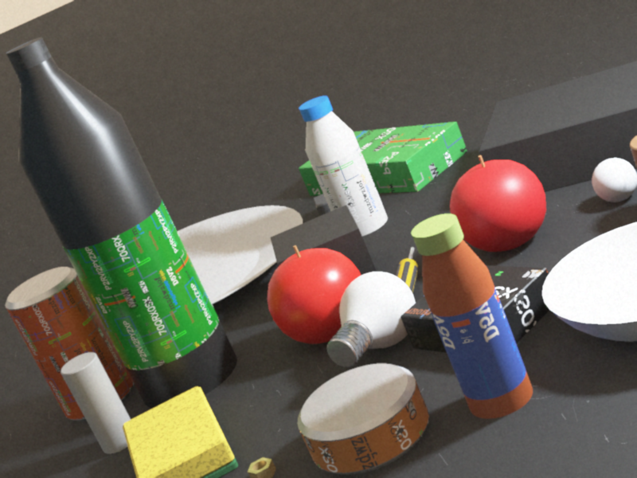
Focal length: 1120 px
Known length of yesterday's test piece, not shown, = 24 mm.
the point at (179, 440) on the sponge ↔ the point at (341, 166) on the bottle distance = 369 mm.
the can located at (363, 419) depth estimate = 721 mm.
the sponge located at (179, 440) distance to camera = 812 mm.
